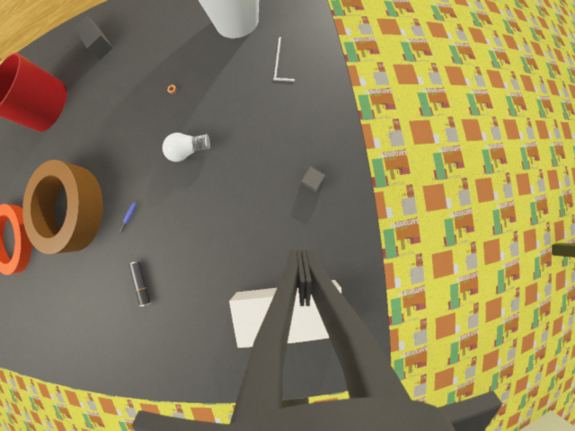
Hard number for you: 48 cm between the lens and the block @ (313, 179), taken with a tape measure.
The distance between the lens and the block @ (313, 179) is 48 cm.
